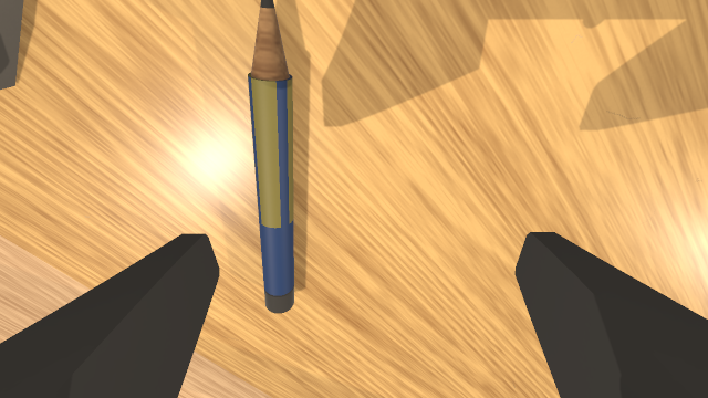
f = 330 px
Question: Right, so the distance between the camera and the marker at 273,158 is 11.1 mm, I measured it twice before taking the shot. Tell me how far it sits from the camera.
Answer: About 11.1 cm, going by the photo. Is 11.1 mm a typo?

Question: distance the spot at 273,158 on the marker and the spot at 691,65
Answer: 13.4 cm

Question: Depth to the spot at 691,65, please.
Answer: 10.1 cm

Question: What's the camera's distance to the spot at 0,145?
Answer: 13.1 cm

